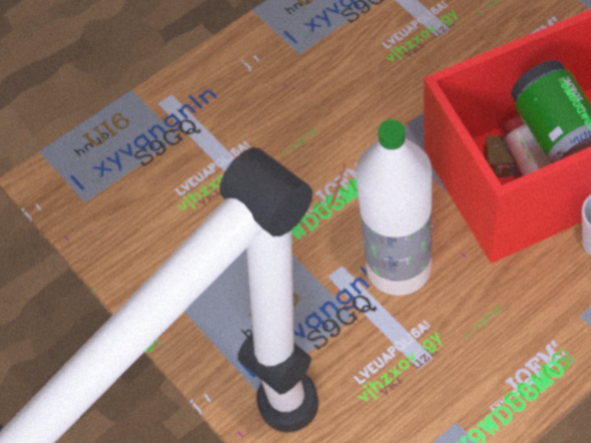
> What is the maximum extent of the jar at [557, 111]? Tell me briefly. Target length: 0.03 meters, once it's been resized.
It's about 0.12 meters long.
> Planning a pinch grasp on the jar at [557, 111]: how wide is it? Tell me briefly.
About 0.08 meters across.
